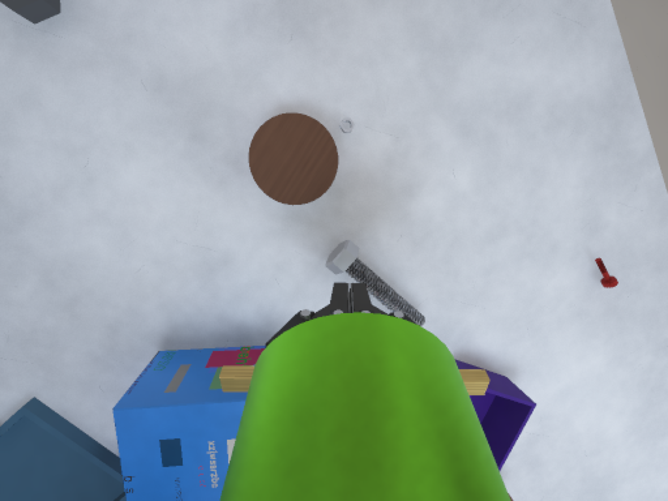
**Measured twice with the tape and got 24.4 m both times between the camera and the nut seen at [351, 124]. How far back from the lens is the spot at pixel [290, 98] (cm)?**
24 centimeters.

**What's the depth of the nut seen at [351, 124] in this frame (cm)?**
24.4 m can't be right. It looks like about 24.4 centimeters.

